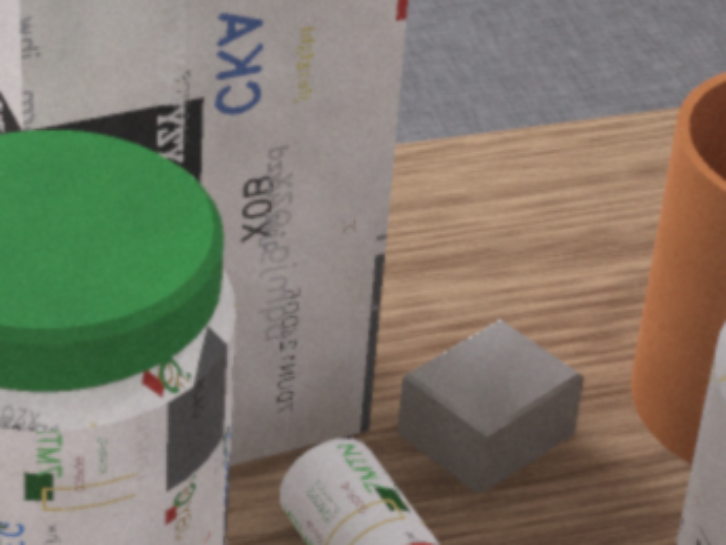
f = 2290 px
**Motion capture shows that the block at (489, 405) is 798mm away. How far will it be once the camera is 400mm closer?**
That would be 398mm.

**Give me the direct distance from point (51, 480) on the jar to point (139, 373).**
Measured in 3D, the distance from point (51, 480) on the jar to point (139, 373) is 36mm.

